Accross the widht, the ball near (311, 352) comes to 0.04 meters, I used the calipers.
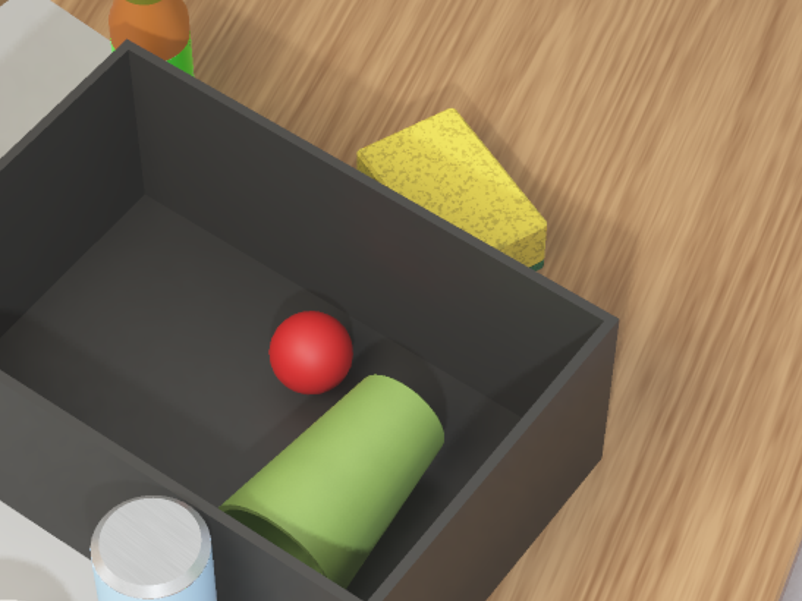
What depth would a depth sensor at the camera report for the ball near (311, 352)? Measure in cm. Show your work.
True size = 4.0 cm (given)
Endpoints: (270, 352), (352, 352)
Apparent size = 352 - 270 = 82 px
Focal length ≈ 2650 px
Depth = focal length × true size / apparent size = 2650 × 4.0 / 82 = 129.3 cm
